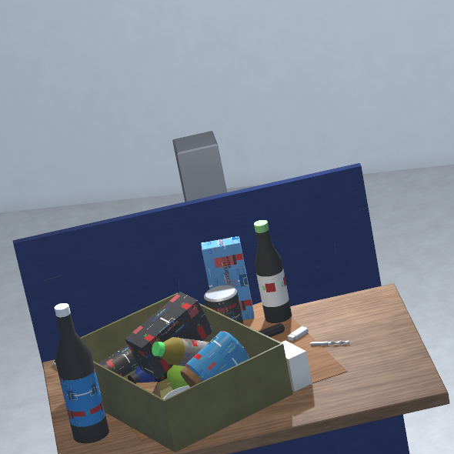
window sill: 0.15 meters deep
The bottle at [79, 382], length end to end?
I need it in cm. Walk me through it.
Distance ≈ 519.1 cm
Opposite edges: (61, 303), (93, 442)
Apparent span = √((93 − 61)² + (442 − 303)²) = 143 px
Focal length ≈ 2530 px
Physical span = distance × apparent span / focal length = 519.1 × 143 / 2530 = 29.3 cm
